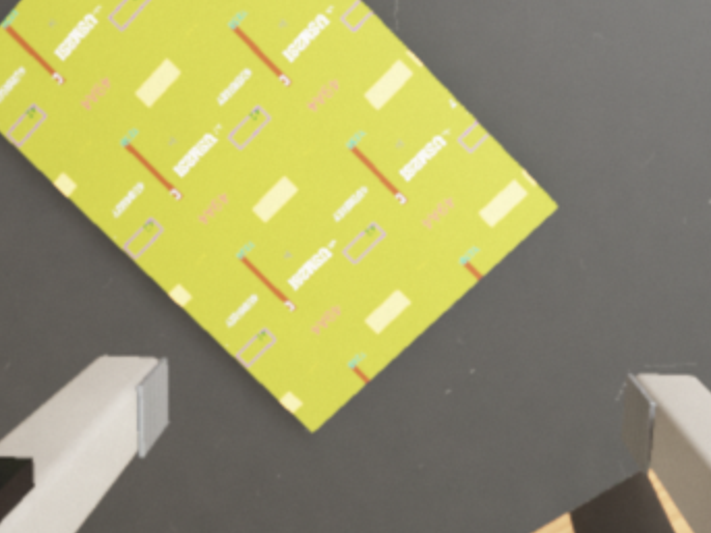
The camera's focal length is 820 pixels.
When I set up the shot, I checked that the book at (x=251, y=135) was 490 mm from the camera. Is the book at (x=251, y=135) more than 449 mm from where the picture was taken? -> yep
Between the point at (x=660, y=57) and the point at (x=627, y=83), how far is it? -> Straight line: 24 mm.
